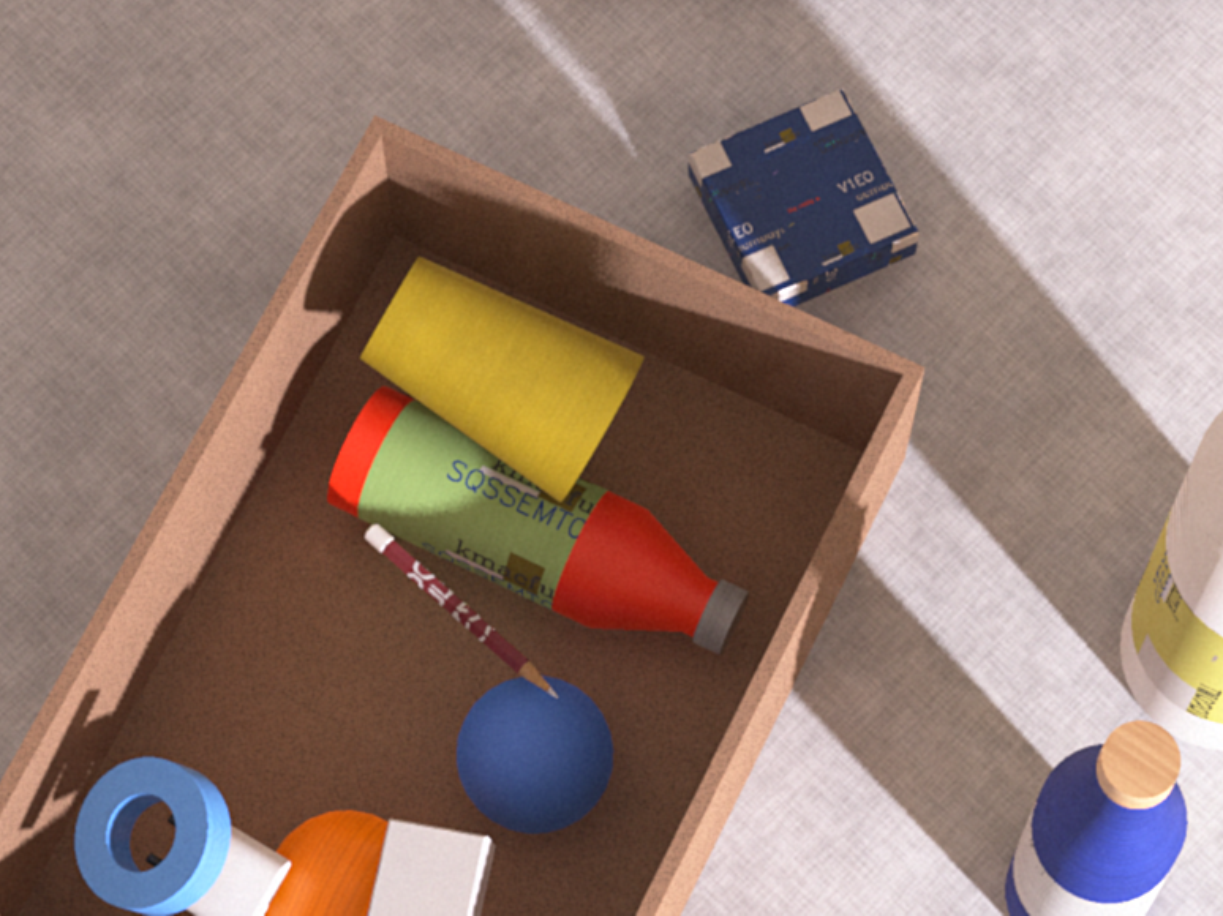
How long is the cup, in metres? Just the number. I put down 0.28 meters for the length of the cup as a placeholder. 0.1
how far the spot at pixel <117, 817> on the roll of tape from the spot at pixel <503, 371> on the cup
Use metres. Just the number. 0.24
